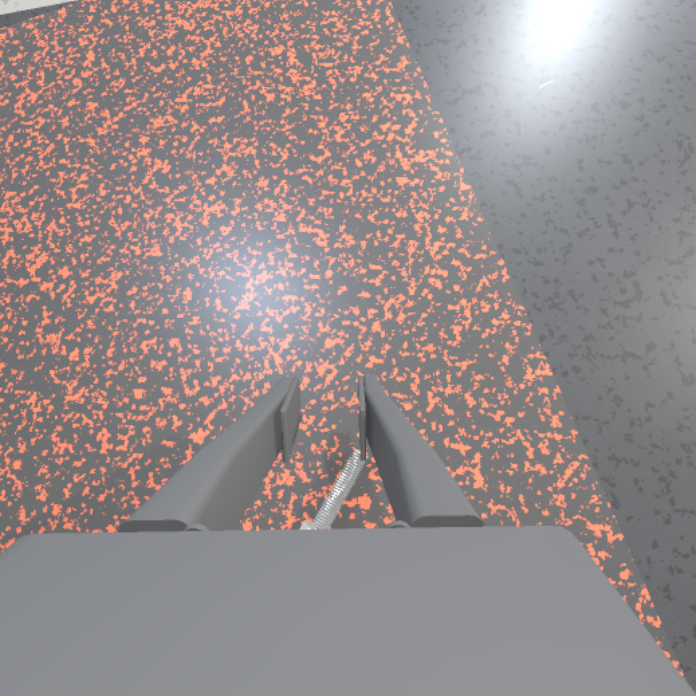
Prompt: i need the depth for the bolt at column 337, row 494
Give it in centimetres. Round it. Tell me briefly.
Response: The bolt at column 337, row 494 is at a depth of 18 cm.

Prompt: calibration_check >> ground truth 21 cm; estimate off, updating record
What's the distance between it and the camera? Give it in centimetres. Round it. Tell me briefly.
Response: In camera coordinates, the bolt at column 337, row 494 has a depth of 21 cm.

